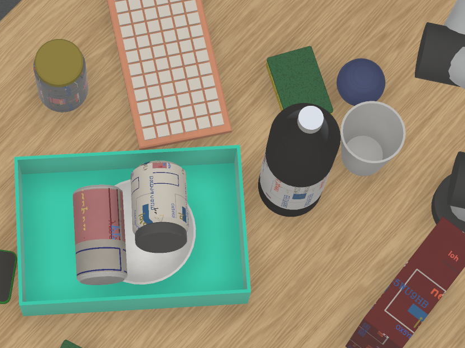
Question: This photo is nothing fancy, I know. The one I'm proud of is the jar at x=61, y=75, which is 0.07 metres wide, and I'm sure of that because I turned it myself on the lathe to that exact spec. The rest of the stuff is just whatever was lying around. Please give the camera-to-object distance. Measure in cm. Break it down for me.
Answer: Real size ≈ 7.0 cm, as given
Opposite edges: (35, 80), (86, 70)
Size in the image = sqrt((86 - 35)^2 + (80 - 70)^2) = 52 px
Focal length ≈ 1680 px
Distance from the camera = focal length * real size / size in the image = 1680 * 7.0 / 52 = 226.2 cm
